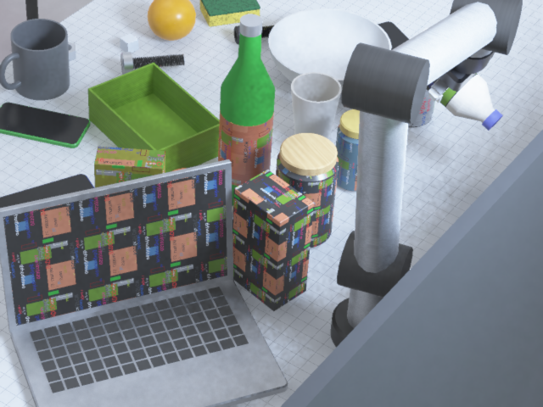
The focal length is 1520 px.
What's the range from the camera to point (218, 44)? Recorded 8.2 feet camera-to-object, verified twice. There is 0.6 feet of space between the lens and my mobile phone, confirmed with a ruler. 8.2 feet
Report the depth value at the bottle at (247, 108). 6.8 feet
